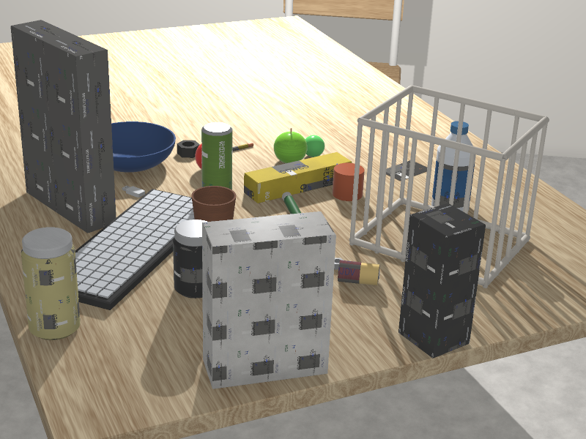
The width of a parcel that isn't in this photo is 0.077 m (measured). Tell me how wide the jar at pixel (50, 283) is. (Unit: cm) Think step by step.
Distance from the camera: about 137.8 cm
Endpoints: (24, 285), (77, 281)
Size in pixels = sqrt((77 - 24)^2 + (285 - 281)^2) = 53 px
Focal length: about 1020 px
Actual size = distance from the camera * size in pixels / focal length = 137.8 * 53 / 1020 = 7.2 cm
